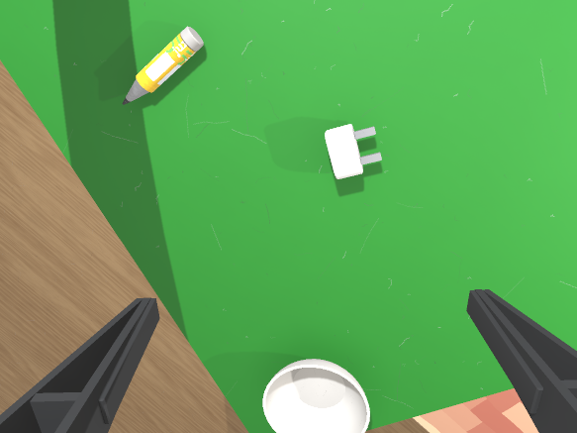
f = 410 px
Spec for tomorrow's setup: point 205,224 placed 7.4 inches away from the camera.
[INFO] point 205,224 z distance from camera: 15.9 inches
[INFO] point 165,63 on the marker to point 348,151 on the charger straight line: 6.6 inches
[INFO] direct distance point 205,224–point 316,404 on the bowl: 9 inches
